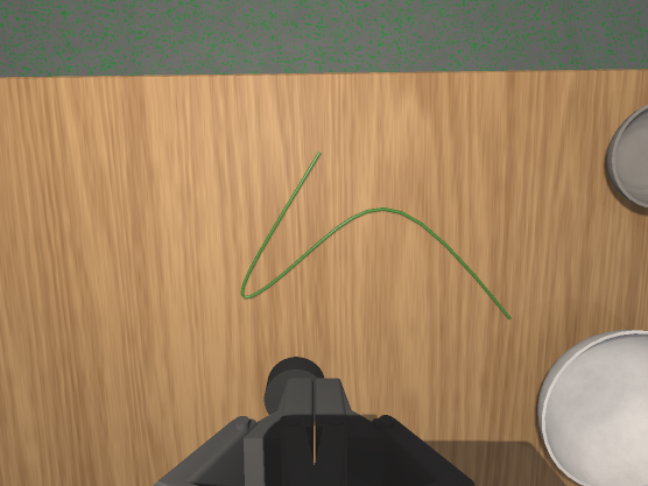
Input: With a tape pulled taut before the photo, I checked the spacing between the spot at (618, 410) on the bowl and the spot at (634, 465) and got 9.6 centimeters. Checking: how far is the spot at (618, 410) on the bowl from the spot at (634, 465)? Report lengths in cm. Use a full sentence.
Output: The distance from the spot at (618, 410) on the bowl to the spot at (634, 465) is 9.6 centimeters.
